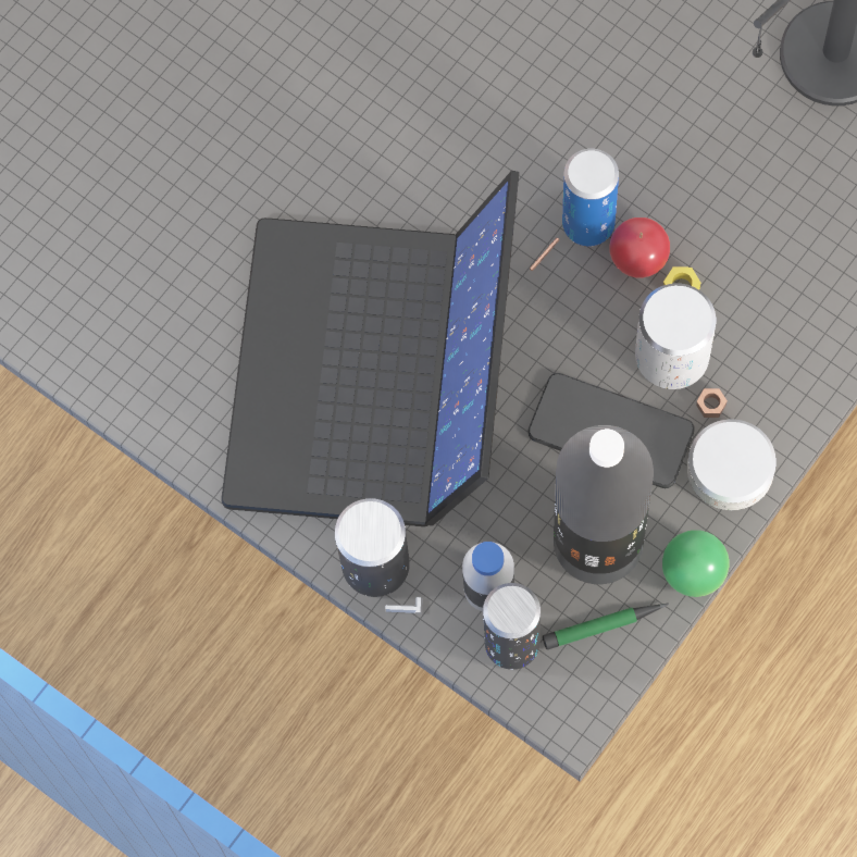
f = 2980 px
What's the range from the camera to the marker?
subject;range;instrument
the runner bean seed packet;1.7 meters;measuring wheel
approximately 2.87 meters
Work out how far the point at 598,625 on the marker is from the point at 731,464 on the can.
approximately 0.2 meters
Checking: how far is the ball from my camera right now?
approximately 2.84 meters
